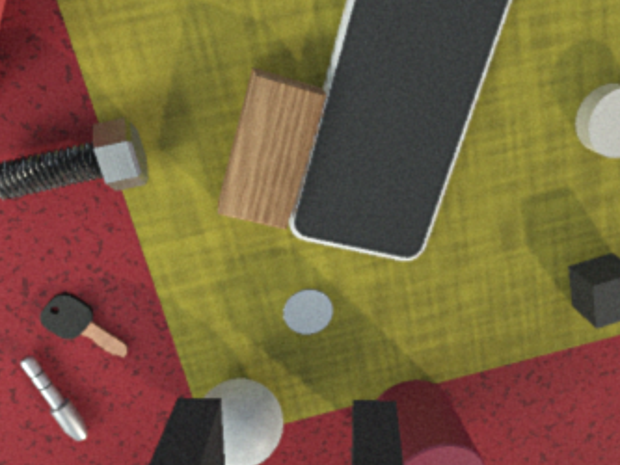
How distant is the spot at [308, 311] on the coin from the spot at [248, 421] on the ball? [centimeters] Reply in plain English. Just about 6cm.
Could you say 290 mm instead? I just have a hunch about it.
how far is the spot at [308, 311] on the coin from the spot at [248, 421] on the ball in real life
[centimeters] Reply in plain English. 6cm or so.
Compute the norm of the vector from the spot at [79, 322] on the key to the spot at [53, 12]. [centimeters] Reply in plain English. Somewhere around 13.6cm.
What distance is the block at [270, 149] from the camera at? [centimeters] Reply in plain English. Somewhere near 27.7cm.
